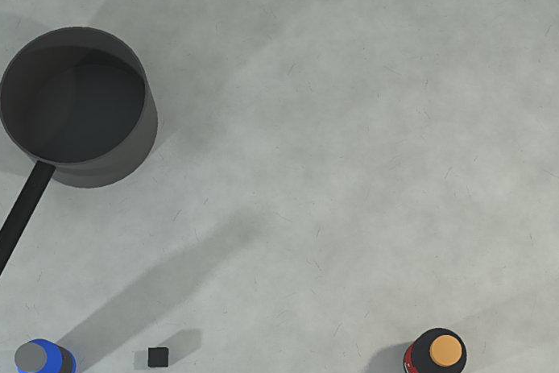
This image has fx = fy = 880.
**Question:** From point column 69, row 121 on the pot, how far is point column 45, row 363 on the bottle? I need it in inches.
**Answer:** 12.5 in

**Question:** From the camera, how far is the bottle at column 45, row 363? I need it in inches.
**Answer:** 36.2 in

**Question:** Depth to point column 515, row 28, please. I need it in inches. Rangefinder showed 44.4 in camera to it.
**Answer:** 44.4 in

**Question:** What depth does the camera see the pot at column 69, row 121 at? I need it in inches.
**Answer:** 43.1 in

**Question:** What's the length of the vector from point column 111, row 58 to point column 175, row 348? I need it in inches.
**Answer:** 14.3 in

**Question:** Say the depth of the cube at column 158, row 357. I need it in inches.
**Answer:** 39.1 in

